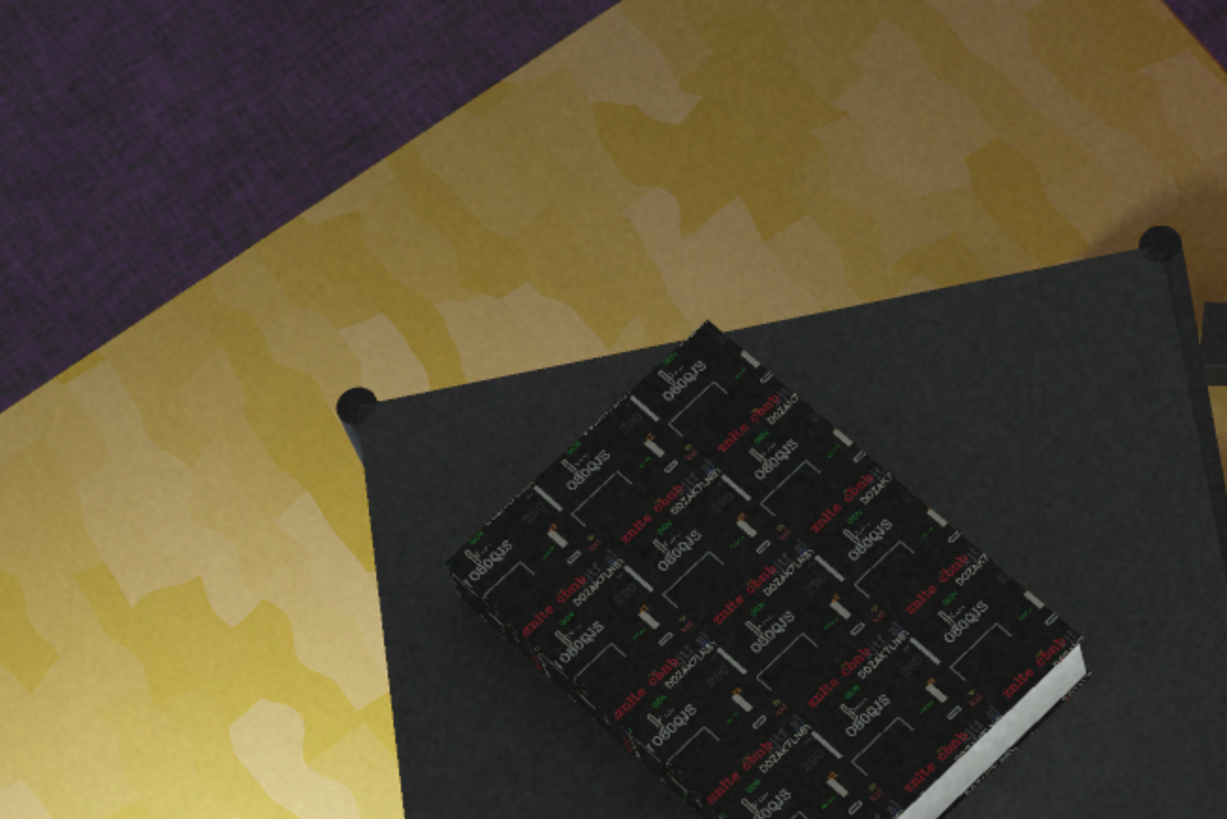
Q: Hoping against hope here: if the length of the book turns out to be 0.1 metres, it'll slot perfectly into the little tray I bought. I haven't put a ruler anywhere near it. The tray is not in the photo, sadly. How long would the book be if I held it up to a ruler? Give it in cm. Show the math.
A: Depth ≈ 215.9 cm
Opposite edges: (576, 441), (967, 795)
Span in pixels = sqrt((967 - 576)^2 + (795 - 441)^2) = 527 px
Focal length ≈ 5280 px
Actual span = depth * span in pixels / focal length = 215.9 * 527 / 5280 = 21.5 cm
